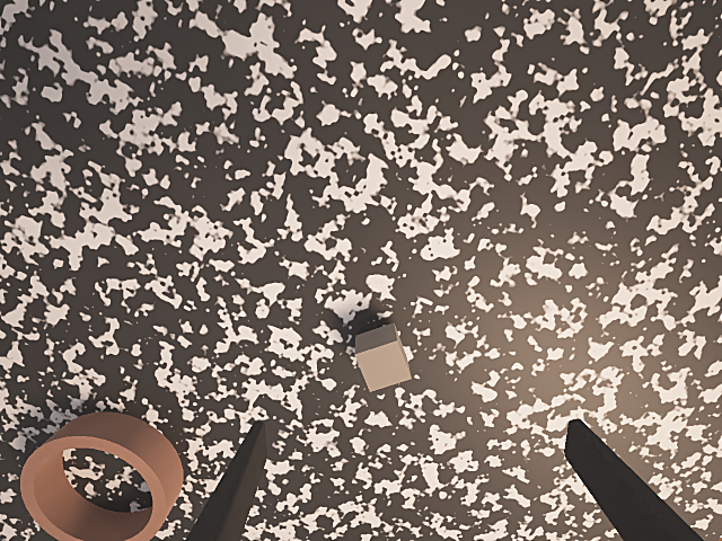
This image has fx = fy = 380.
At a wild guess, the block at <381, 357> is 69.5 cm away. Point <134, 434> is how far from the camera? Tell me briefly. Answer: Estimated at 24.7 cm.
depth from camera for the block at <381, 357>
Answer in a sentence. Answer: The depth is 21.6 cm.
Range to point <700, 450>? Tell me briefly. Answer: About 25.9 cm.
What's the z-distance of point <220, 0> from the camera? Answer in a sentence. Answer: That's 19.3 cm.
